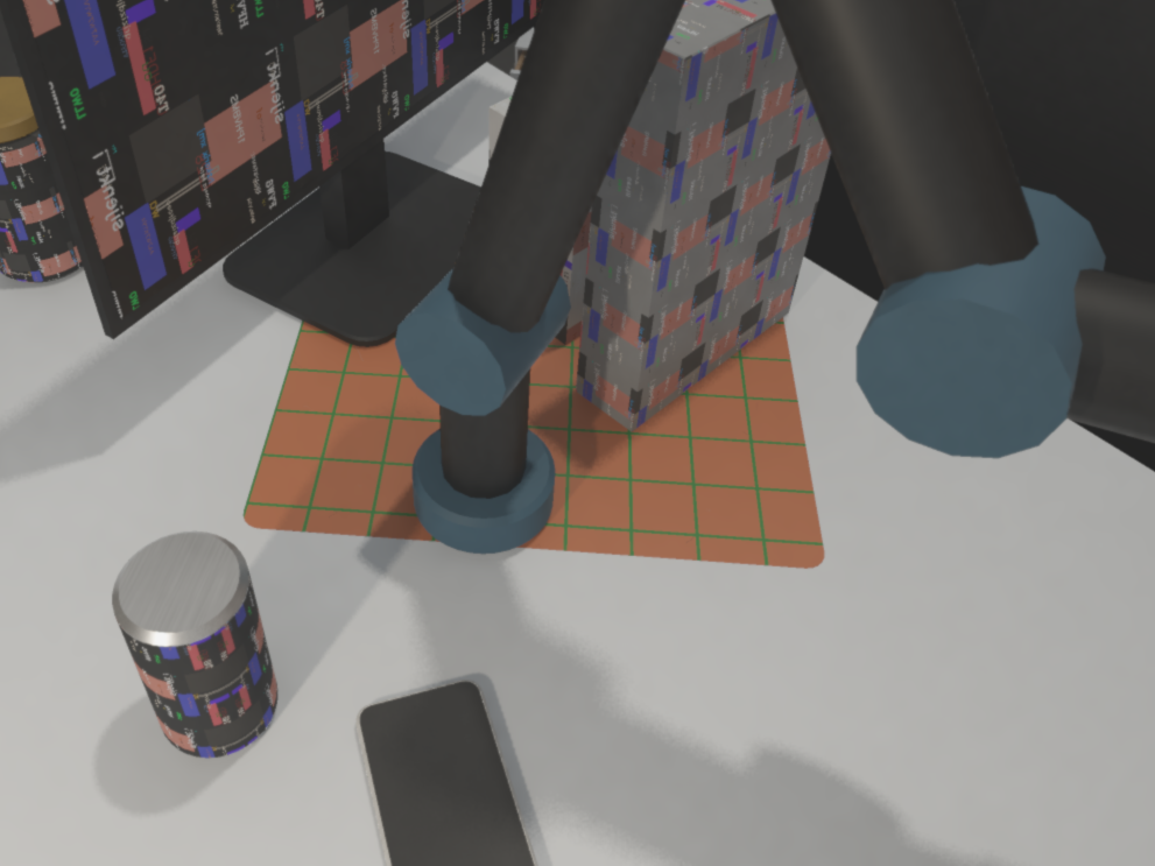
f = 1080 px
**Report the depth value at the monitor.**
The z-distance from the camera to the monitor is 69.2 centimeters.

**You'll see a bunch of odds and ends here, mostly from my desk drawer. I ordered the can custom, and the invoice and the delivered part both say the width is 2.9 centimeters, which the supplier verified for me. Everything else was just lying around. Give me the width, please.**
The physical width of the can comes out to 2.9 centimeters.

